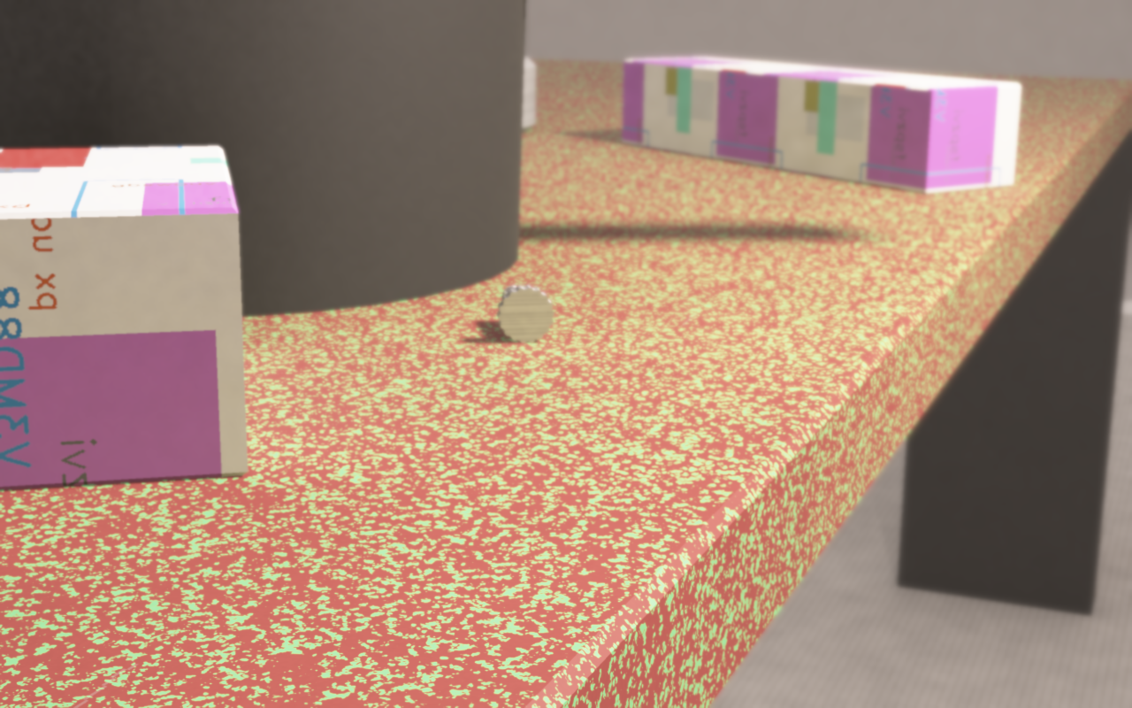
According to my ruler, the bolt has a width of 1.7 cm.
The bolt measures 1.7 cm across.
